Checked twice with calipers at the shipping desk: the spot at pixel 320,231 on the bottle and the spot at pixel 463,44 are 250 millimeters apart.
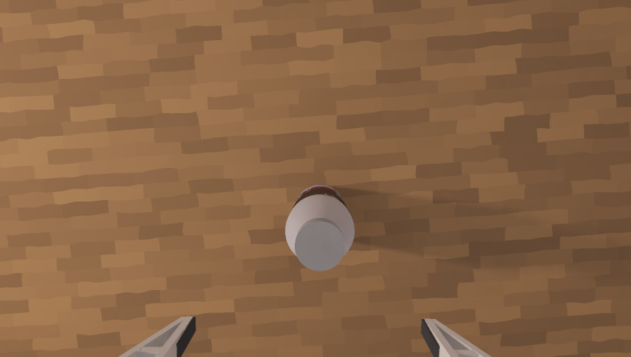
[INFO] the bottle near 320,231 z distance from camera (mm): 225
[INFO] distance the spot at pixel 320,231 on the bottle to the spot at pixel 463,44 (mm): 250
